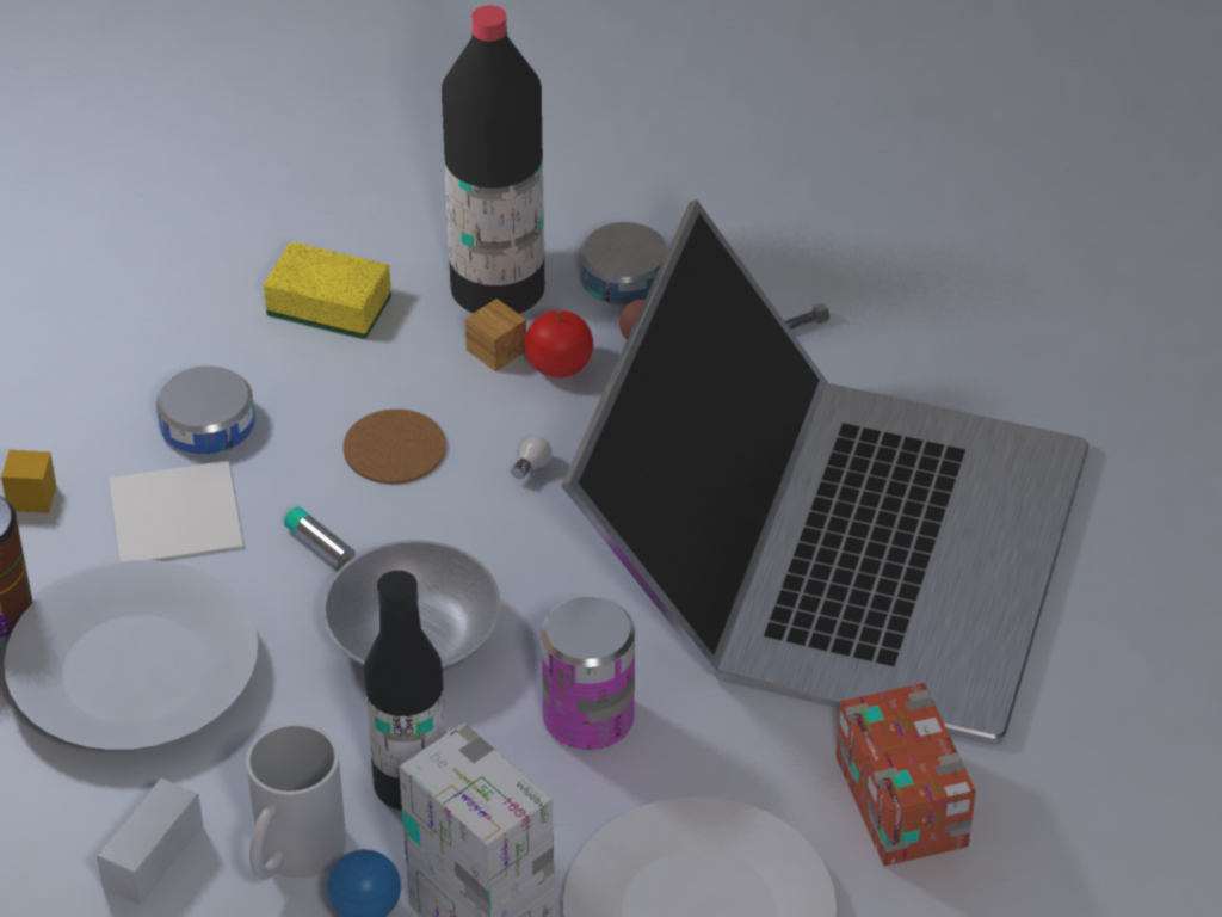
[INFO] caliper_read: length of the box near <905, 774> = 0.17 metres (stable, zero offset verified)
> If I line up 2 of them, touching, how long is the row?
That would be 0.34 metres.
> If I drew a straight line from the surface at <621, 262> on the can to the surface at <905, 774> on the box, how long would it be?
Straight line: 0.85 metres.
